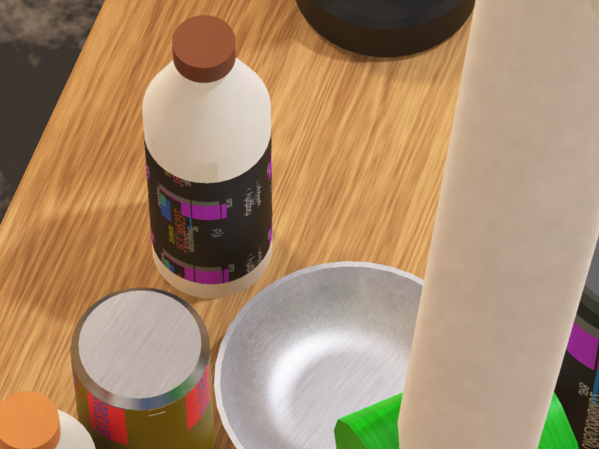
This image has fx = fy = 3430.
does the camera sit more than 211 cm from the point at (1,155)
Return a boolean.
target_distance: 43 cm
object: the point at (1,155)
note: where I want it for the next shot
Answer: true
